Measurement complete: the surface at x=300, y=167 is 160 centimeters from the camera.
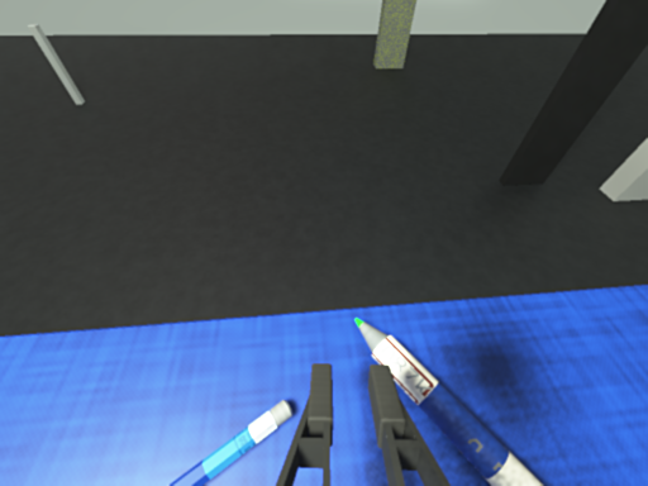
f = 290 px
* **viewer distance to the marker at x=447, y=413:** 12.5 centimeters
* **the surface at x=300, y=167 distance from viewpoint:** 160 centimeters
